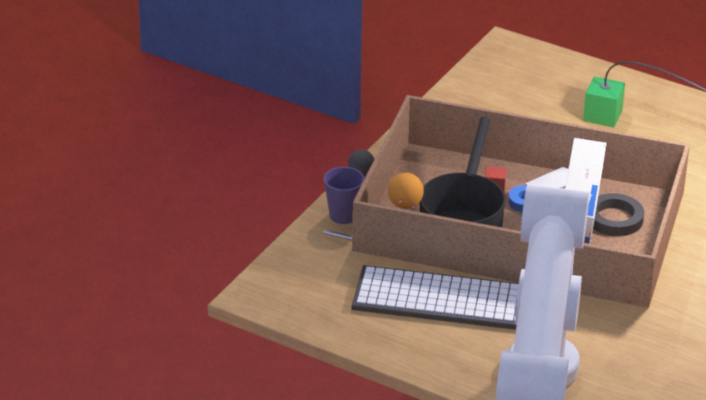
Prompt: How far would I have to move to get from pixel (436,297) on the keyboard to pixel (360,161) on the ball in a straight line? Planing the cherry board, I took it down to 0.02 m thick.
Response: I'd say 0.4 m.

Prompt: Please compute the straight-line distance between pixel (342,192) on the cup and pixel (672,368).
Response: About 0.8 m apart.

